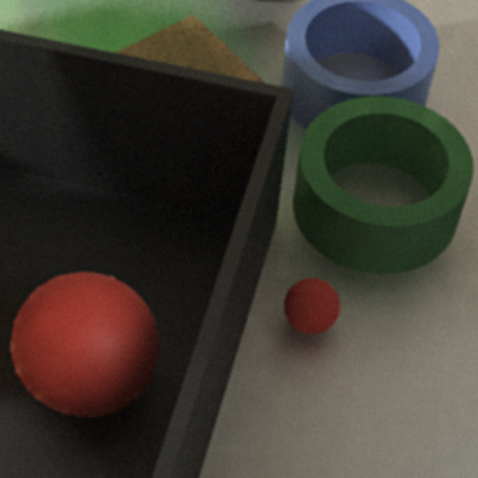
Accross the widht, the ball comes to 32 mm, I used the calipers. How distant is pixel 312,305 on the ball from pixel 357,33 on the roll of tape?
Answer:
245 mm.
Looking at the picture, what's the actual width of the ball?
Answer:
32 mm.
